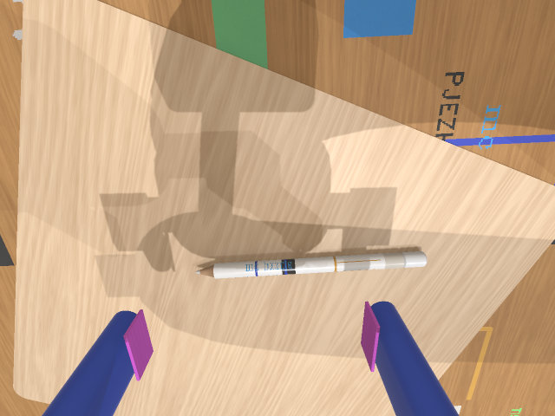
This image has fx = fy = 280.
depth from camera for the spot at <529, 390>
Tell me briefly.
Looks like 198 mm.
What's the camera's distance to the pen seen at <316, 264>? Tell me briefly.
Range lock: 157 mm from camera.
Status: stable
From what you told me, 157 mm.
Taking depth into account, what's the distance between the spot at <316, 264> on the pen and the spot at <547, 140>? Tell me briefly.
I get 134 mm.
